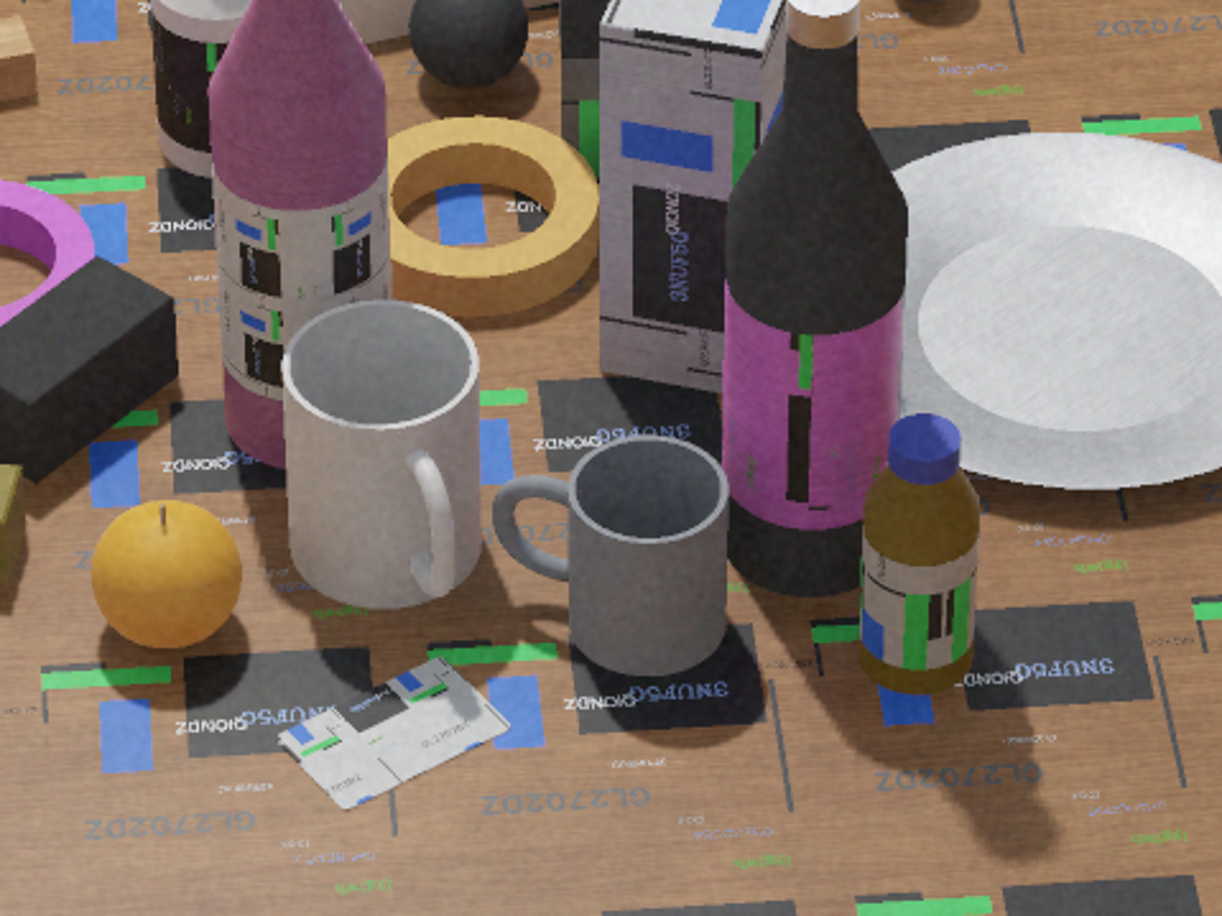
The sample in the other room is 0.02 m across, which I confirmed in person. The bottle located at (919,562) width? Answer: 0.05 m.
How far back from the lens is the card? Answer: 2.71 m.
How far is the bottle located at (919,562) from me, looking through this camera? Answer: 2.68 m.
